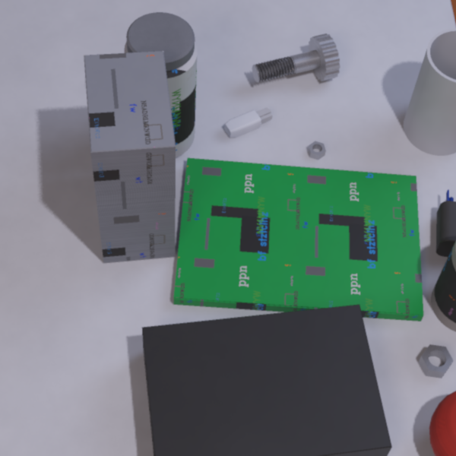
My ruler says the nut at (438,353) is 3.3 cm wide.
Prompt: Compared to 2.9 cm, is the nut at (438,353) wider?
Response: Yep.

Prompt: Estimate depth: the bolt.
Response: The camera is 134.1 cm from the bolt.

